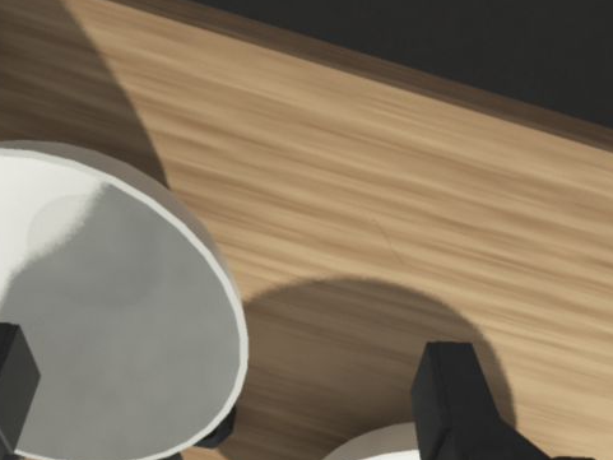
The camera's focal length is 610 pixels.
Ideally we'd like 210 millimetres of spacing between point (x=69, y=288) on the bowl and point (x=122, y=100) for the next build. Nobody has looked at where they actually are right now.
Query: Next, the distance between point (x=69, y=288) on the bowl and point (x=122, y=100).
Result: 107 millimetres
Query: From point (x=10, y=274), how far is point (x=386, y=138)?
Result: 195 millimetres
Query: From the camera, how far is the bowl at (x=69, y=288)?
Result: 305 millimetres
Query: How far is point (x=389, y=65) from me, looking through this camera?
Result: 265 millimetres
